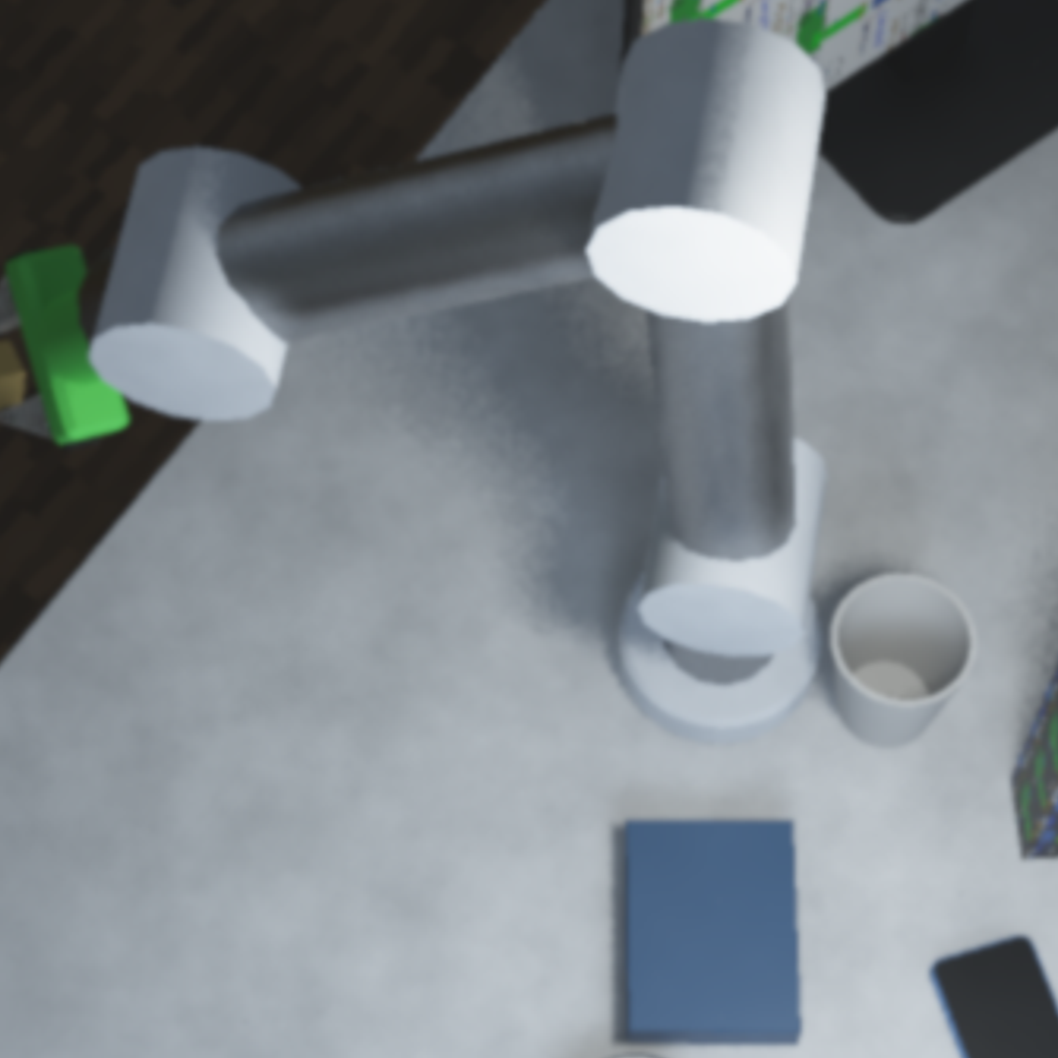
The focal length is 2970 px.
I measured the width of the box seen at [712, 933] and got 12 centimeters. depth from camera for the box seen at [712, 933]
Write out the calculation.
Actual span = 12.0 cm (given)
Edge pixels: (626, 931), (797, 931)
Apparent span = 797 − 626 = 171 px
Depth = focal length × actual span / apparent span = 2970 × 12.0 / 171 = 208.4 cm
